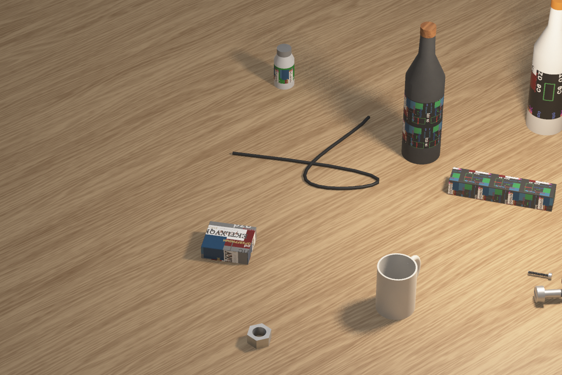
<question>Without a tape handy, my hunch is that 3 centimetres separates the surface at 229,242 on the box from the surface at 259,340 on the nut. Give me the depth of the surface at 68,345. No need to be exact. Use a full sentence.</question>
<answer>The z-distance from the camera to the surface at 68,345 is 311 centimetres.</answer>
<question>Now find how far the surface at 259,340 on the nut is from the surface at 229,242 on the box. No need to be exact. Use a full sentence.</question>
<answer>Between the surface at 229,242 on the box and the surface at 259,340 on the nut, the distance is 25 centimetres.</answer>
